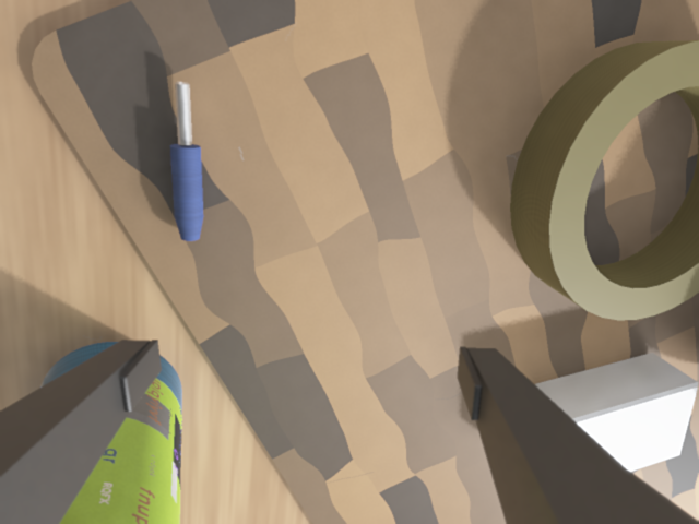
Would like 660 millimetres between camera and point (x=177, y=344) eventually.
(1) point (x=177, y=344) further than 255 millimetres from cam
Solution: no
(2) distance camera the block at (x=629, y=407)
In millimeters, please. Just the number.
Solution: 217
